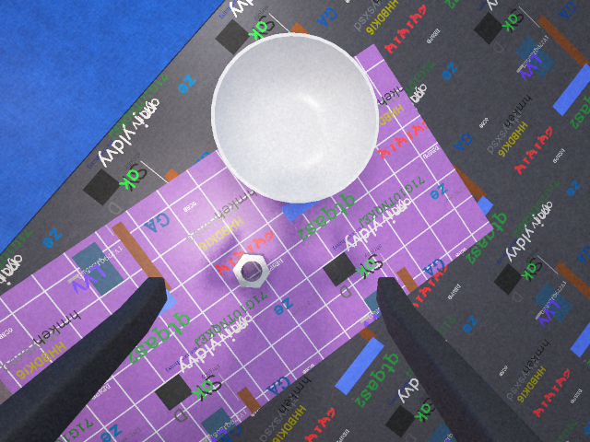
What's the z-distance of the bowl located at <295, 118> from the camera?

Approx. 0.38 m

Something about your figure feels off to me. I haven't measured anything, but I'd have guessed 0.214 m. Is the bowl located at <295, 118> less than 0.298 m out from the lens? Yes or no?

No

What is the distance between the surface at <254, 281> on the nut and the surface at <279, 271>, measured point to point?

Approx. 0.032 m

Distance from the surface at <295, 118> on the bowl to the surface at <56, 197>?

Approx. 0.247 m

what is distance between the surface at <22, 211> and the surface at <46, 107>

Approx. 0.277 m

